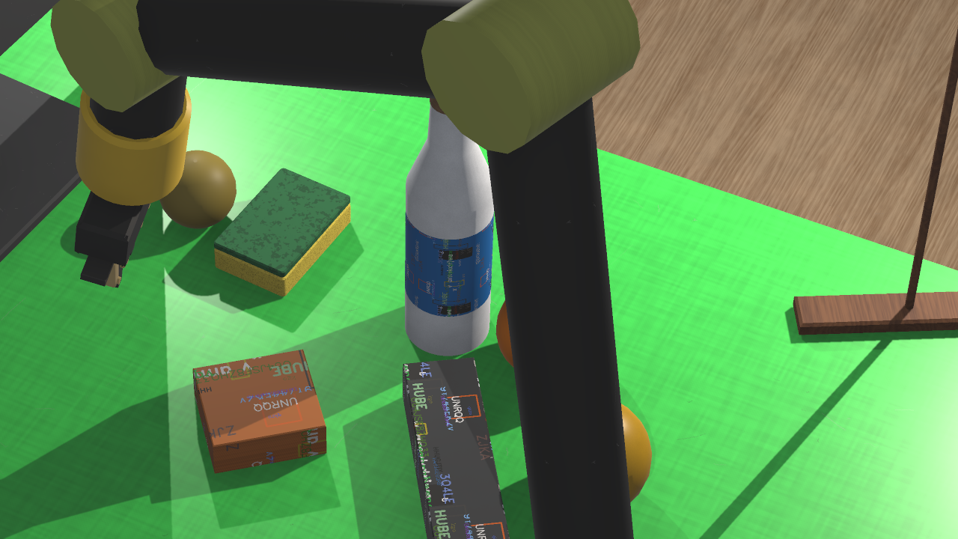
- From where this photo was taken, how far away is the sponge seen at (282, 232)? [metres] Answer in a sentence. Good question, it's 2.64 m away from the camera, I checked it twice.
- You said it's 2.64 m.
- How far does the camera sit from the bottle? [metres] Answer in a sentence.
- It's 2.48 m away.
